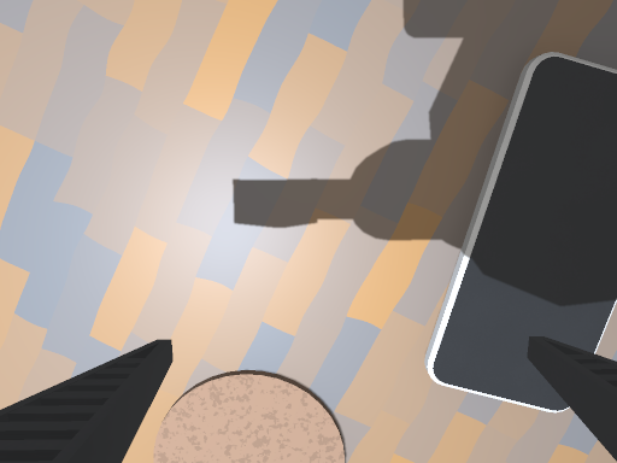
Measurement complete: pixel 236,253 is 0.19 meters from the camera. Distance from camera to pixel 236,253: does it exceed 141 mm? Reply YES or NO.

YES

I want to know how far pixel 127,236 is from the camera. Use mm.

188 mm

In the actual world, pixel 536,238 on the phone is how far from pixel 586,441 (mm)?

106 mm

